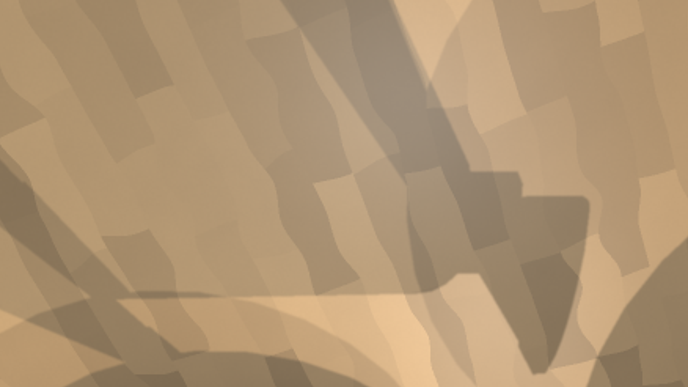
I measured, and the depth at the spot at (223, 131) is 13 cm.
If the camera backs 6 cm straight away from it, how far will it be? 19 cm
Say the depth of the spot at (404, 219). 13 cm
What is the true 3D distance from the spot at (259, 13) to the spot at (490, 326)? 10 cm
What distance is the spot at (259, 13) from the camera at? 12 cm
